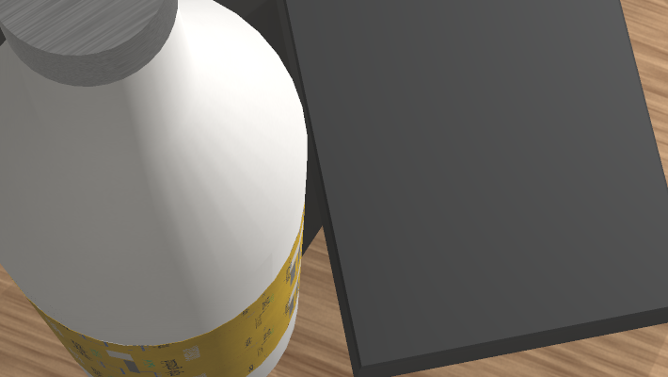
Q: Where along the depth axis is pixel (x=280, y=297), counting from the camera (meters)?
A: 0.46
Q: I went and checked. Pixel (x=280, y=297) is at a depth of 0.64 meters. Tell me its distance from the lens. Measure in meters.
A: 0.64
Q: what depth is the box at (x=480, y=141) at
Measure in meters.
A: 0.77
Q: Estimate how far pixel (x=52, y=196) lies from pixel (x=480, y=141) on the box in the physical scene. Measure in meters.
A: 0.31
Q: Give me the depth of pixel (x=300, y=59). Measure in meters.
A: 0.77
